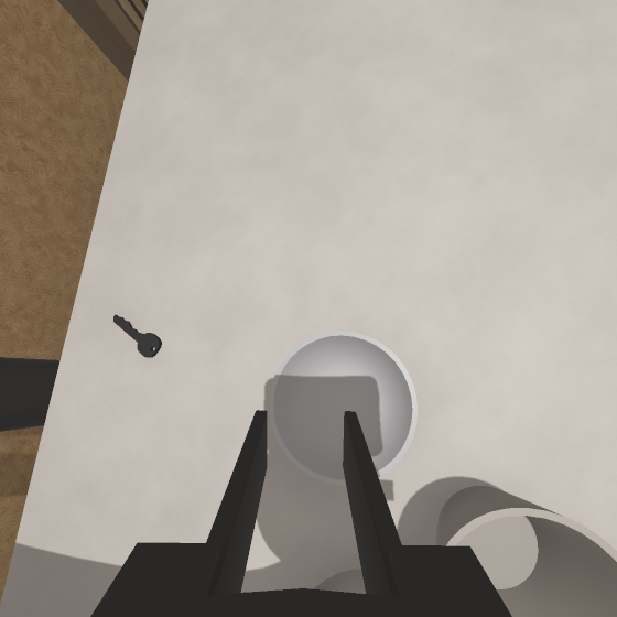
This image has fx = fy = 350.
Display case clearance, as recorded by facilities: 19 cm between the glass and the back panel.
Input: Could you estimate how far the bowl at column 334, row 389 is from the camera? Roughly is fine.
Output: 24 cm
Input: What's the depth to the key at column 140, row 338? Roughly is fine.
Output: 28 cm
